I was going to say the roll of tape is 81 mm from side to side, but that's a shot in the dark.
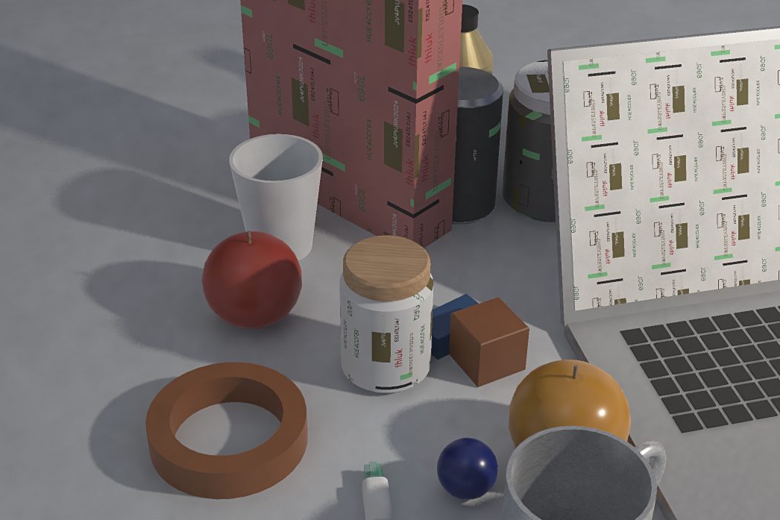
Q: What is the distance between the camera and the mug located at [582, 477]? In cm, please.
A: About 74.9 cm.
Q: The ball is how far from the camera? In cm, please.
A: About 76.4 cm.
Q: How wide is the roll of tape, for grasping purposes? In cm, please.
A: About 10.5 cm.
